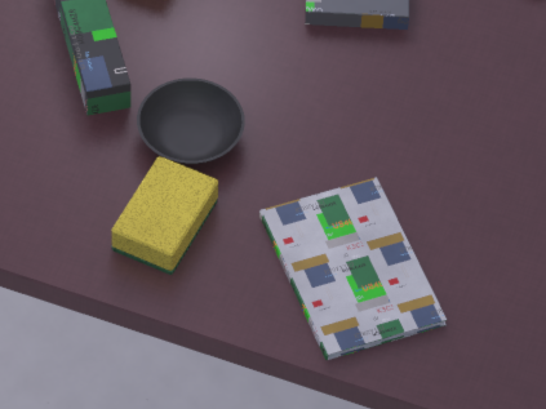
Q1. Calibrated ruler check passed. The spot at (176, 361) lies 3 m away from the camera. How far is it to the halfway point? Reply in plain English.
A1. It works out to 1.5 m.

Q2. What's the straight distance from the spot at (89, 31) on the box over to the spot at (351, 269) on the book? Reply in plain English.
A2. I get 0.27 m.

